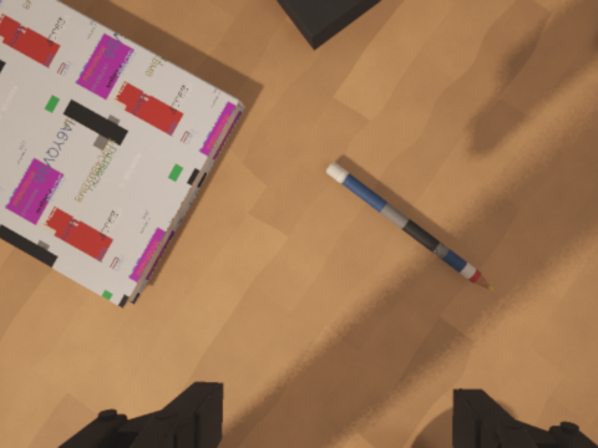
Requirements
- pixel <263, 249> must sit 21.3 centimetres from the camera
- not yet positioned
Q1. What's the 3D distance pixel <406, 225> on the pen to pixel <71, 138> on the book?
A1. 21.6 centimetres.

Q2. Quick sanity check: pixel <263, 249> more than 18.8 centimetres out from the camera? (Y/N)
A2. Y.

